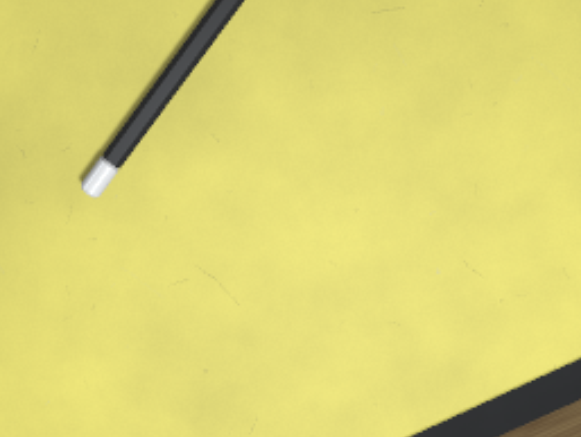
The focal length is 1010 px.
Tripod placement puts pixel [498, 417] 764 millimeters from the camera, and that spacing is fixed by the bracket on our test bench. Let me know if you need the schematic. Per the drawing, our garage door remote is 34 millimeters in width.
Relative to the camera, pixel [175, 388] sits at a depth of 271 millimeters.
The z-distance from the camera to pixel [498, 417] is 764 millimeters.
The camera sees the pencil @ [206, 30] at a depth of 246 millimeters.
